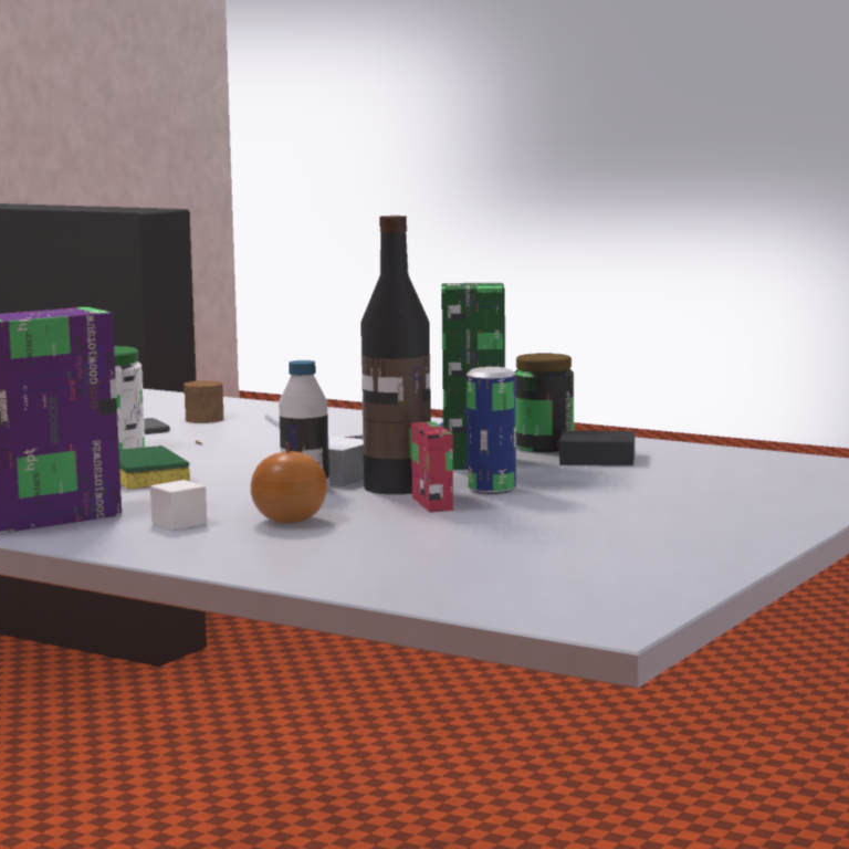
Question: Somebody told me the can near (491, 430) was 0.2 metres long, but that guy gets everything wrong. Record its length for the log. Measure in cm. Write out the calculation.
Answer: Distance from the camera: about 192.7 cm
Edges: (491, 367), (492, 493)
Apparent size = sqrt((492 - 491)^2 + (493 - 367)^2) = 126 px
Focal length: about 1780 px
Physical size = distance from the camera * apparent size / focal length = 192.7 * 126 / 1780 = 13.6 cm
